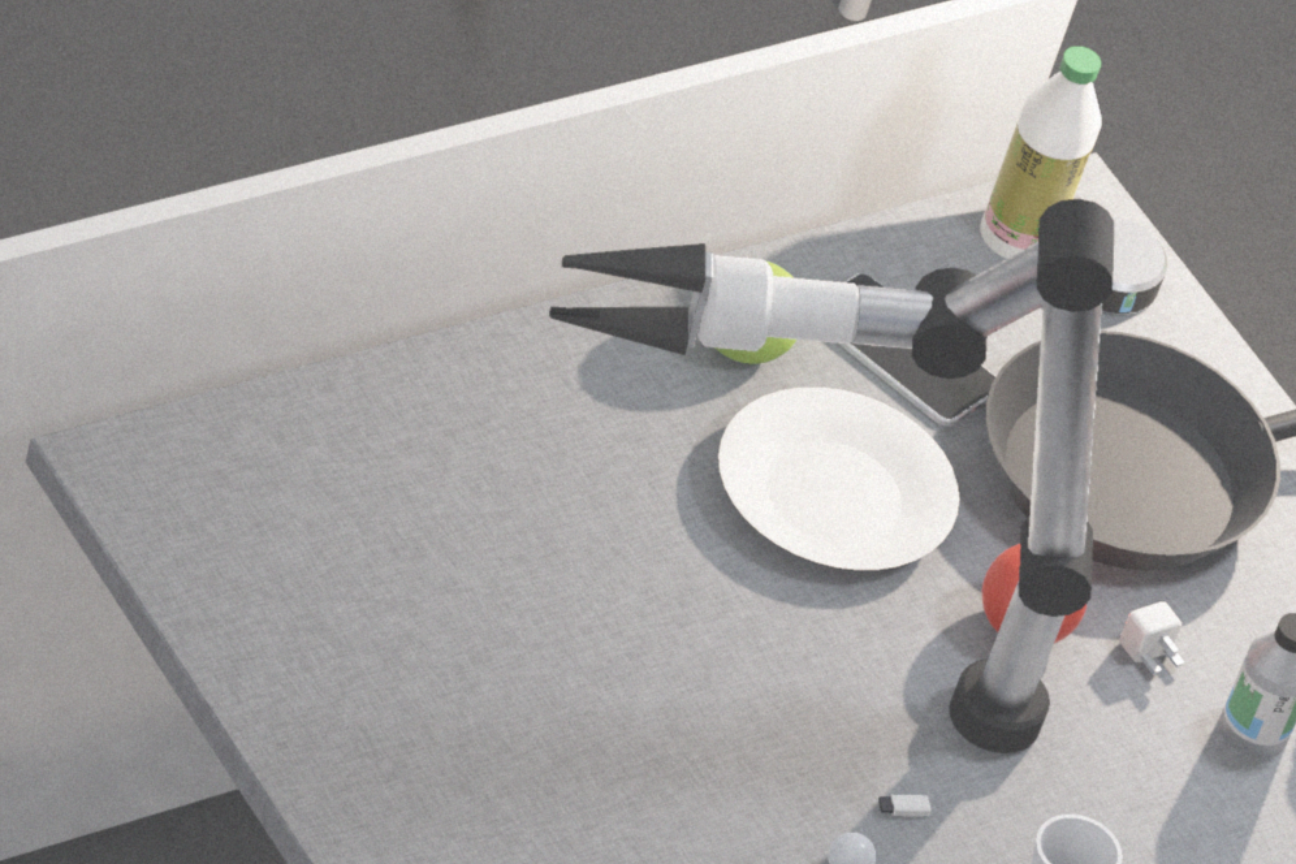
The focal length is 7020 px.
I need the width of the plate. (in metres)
0.19 m
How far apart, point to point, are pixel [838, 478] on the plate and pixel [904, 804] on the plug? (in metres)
0.34 m
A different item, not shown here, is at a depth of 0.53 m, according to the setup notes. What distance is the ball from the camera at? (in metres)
5.16 m
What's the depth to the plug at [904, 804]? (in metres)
5.23 m
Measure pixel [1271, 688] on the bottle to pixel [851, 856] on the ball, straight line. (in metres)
0.37 m
